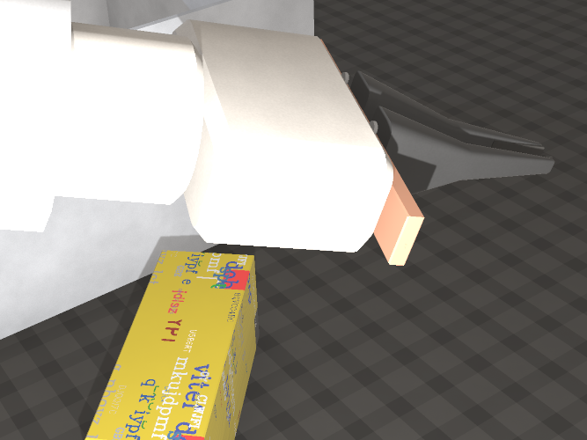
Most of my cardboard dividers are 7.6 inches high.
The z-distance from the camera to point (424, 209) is 35.8 inches.
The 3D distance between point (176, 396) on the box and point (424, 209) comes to 14.8 inches.
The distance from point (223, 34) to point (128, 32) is 1.9 inches.
